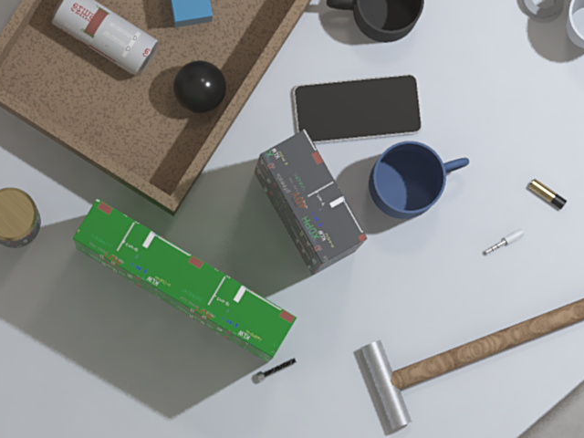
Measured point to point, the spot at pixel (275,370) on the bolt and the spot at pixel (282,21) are 0.4 meters apart.
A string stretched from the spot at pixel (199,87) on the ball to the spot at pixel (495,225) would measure 0.4 meters.
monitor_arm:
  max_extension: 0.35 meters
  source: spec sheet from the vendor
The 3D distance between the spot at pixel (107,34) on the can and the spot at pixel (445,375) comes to 0.6 meters.
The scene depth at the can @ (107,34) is 3.6 meters.
